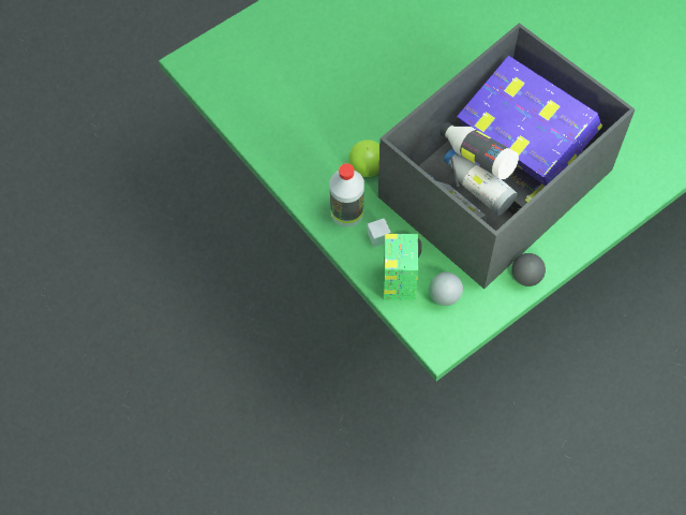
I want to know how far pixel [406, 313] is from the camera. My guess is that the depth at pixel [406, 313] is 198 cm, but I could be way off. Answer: Approximately 219 cm
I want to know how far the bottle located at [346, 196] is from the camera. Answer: Approximately 218 cm
